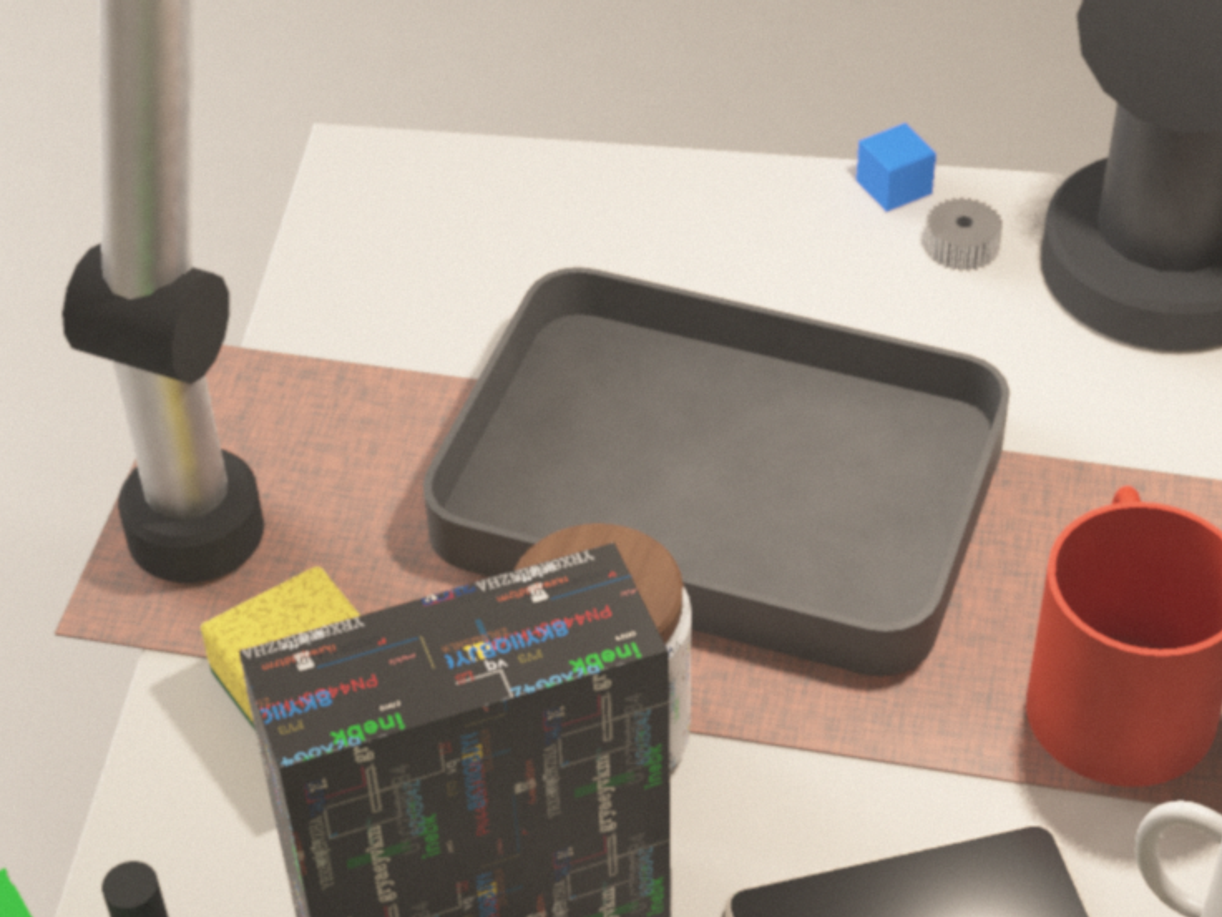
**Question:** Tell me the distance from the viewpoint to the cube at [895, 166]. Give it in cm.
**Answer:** 140.1 cm

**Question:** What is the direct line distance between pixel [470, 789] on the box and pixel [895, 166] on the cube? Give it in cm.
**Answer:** 57.4 cm

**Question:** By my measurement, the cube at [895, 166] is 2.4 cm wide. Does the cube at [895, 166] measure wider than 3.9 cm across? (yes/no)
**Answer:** no

